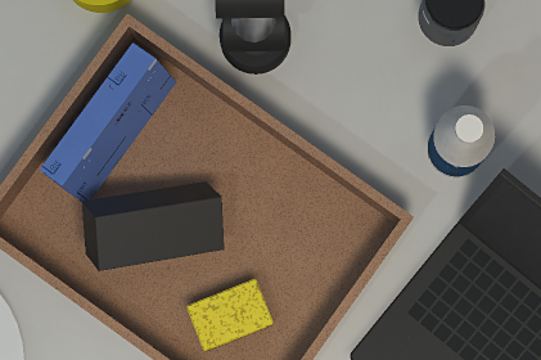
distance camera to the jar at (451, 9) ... 2.3 m
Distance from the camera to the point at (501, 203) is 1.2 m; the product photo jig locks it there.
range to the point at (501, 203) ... 1.2 m
